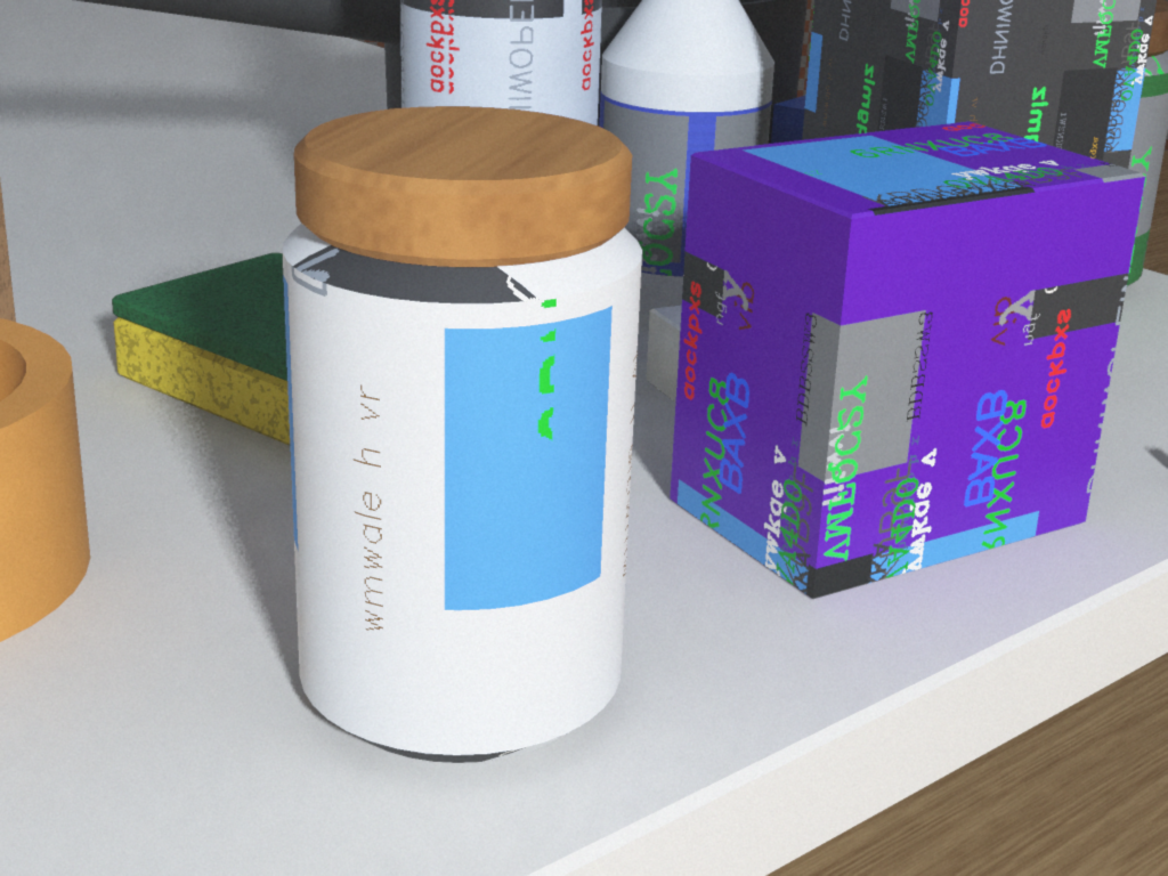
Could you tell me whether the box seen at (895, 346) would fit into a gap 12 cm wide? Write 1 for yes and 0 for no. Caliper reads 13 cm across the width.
0
